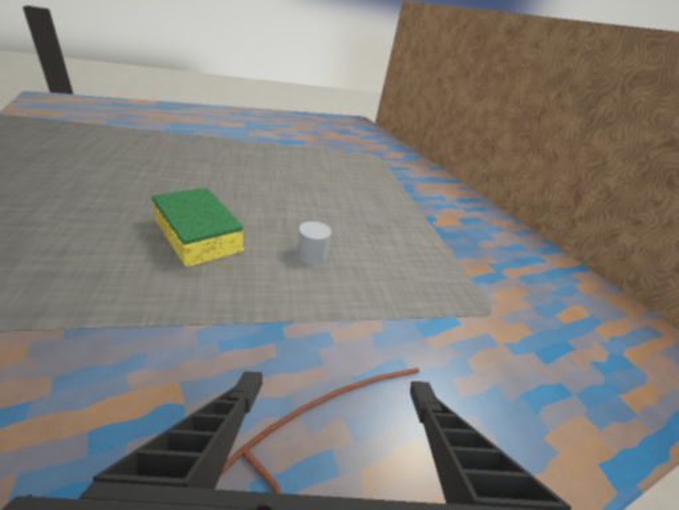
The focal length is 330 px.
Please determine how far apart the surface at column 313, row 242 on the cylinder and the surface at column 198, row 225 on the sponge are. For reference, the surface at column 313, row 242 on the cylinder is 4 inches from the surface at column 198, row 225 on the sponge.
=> 4 inches
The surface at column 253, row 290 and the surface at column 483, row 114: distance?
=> Approx. 20.1 inches
